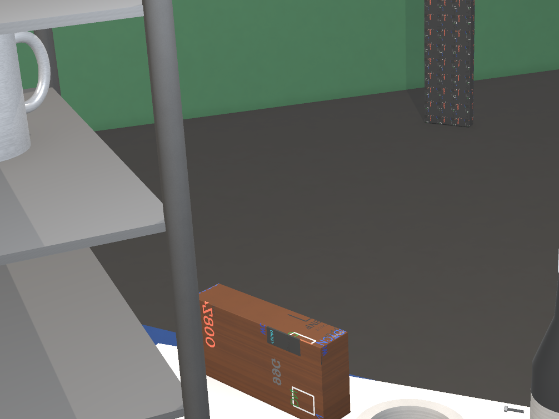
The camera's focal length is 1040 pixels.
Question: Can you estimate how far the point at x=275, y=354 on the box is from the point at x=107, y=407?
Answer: 257 mm

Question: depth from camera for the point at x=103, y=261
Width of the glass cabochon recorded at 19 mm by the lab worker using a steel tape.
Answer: 2923 mm

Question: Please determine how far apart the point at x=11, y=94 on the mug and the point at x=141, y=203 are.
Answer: 171 mm

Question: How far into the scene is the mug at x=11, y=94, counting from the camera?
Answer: 795 mm

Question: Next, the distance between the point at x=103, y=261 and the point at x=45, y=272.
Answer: 2008 mm

